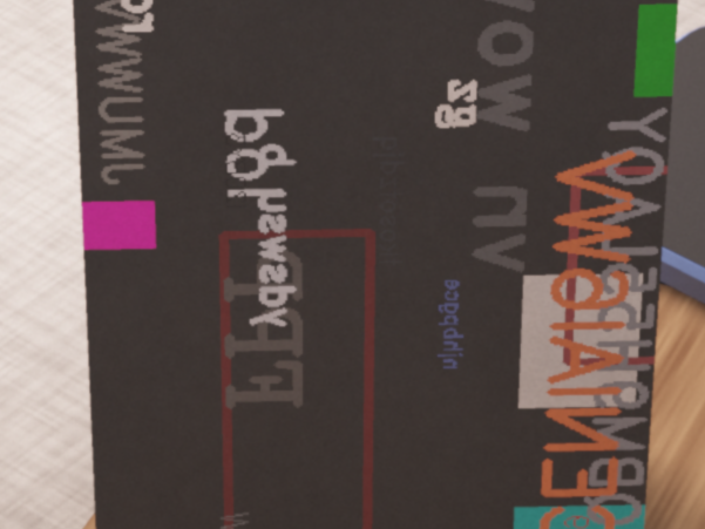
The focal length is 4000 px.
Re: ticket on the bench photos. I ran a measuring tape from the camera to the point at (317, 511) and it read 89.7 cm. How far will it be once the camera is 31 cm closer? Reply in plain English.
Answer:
That would be 58.7 cm.
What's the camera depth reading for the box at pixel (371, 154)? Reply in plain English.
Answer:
The depth is 83.6 cm.
